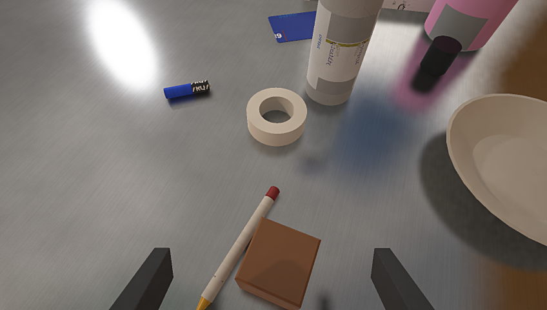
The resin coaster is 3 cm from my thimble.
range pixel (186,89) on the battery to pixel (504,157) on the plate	30 cm
